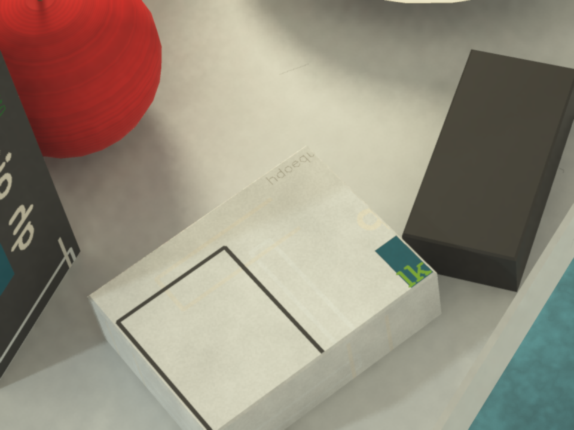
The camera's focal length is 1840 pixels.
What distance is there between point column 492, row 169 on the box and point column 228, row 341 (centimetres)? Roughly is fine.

11

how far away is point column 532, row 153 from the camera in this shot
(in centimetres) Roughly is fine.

62

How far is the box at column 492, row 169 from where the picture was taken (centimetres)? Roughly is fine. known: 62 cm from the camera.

62

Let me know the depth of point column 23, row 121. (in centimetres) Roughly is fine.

58

